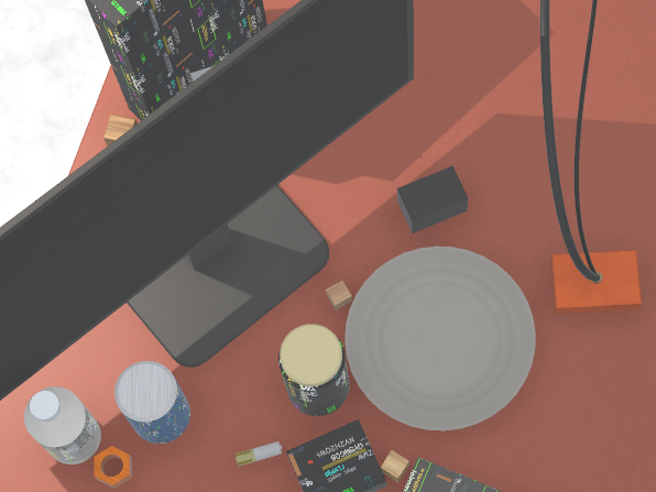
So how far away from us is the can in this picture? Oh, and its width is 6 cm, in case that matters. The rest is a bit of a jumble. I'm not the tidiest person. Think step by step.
True size = 6.0 cm (from the question)
Edges: (127, 419), (177, 385)
Size in pixels = √((177 − 127)² + (419 − 385)²) = 60 px
Focal length ≈ 1780 px
Depth = focal length × true size / size in pixels = 1780 × 6.0 / 60 = 178.0 cm
